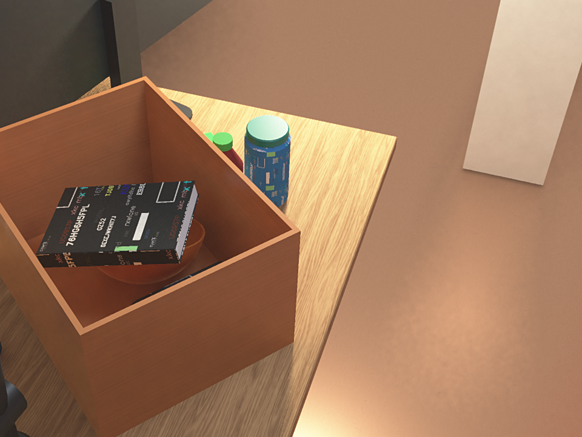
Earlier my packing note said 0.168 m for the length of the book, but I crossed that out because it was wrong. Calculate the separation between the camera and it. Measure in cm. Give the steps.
Real size ≈ 20.3 cm
Endpoints: (46, 229), (191, 221)
Apparent size = √((191 - 46)² + (229 - 221)²) = 145 px
Focal length ≈ 870 px
Depth = focal length · real size / apparent size = 870 · 20.3 / 145 = 121.8 cm
